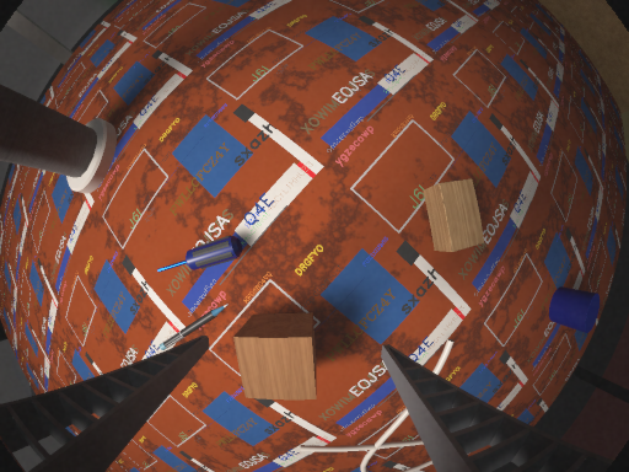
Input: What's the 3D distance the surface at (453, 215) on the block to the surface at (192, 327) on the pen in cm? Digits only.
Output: 22.5
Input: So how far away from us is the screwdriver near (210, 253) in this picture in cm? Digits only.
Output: 15.9
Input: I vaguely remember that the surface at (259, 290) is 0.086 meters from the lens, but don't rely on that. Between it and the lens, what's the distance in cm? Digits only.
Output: 17.6
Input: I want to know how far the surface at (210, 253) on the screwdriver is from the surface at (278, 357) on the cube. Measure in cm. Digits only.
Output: 8.7
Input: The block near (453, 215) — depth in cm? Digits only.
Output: 14.7
